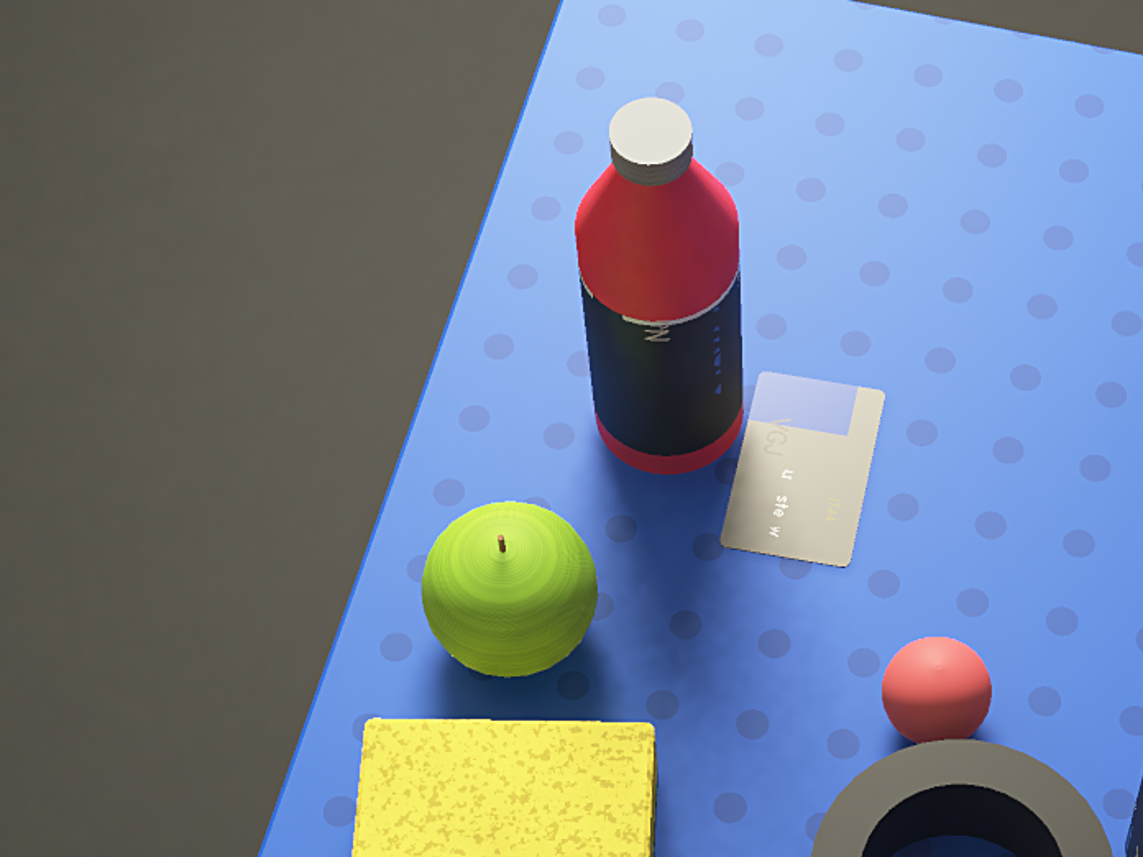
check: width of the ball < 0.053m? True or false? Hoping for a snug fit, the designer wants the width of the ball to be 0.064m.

true

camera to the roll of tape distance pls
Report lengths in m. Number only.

1.097

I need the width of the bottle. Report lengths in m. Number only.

0.06

